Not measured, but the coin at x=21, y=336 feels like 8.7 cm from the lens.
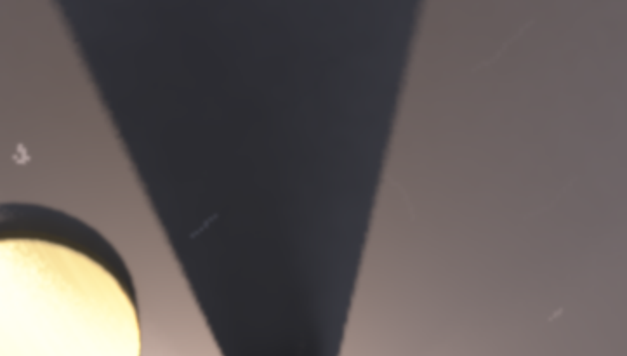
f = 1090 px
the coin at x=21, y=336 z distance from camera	9 cm
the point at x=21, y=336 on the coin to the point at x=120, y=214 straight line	1.4 cm
